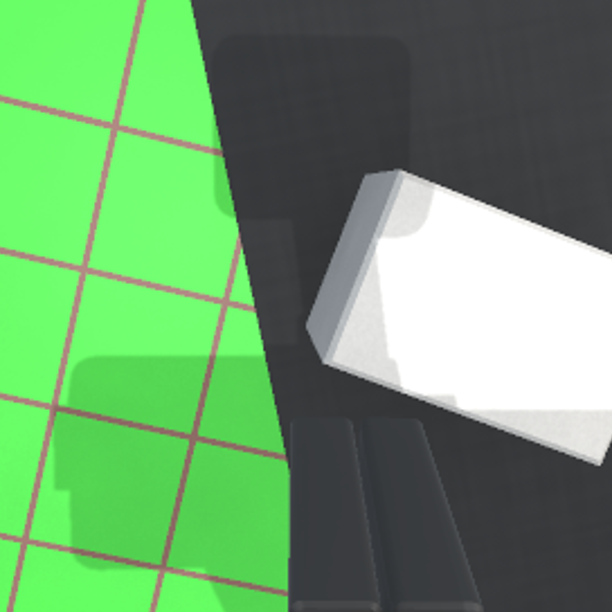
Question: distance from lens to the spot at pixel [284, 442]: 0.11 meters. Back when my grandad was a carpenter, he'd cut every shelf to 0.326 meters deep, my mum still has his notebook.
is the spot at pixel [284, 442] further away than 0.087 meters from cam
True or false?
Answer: True

